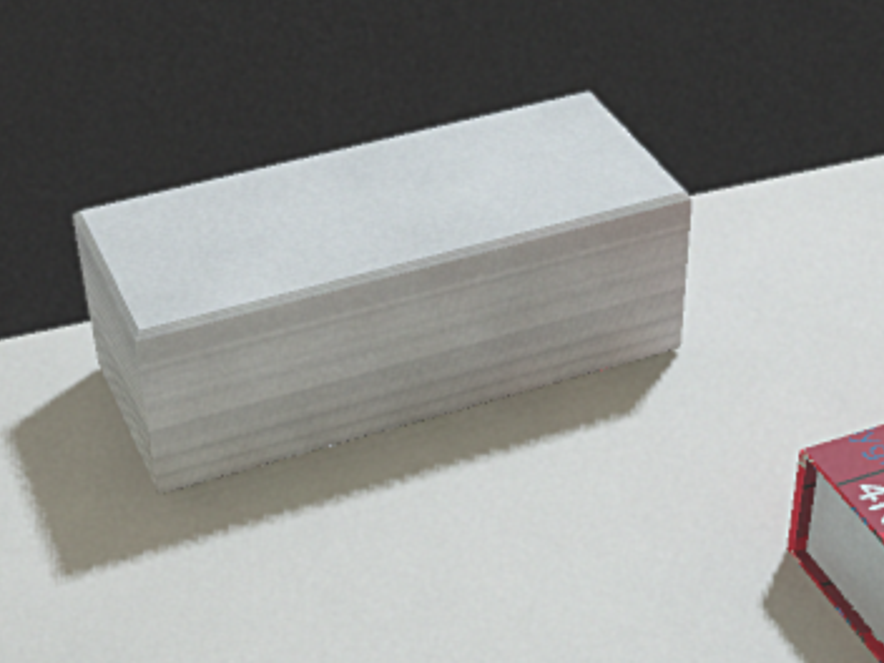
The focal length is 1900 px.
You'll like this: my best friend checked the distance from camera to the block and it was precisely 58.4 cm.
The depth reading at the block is 58.4 cm.
